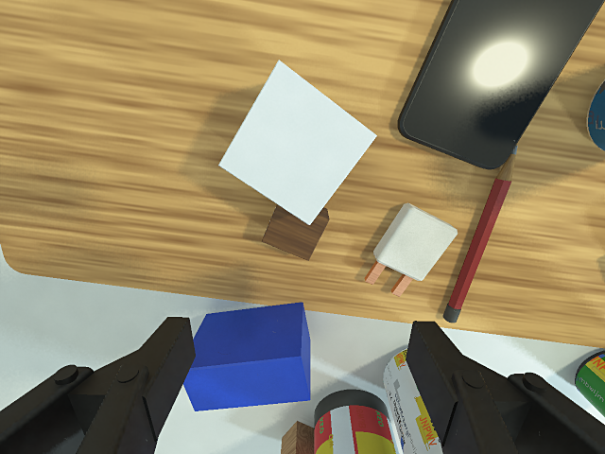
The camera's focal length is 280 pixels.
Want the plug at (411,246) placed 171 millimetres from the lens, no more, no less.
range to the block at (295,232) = 170 millimetres.
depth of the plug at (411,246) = 180 millimetres.
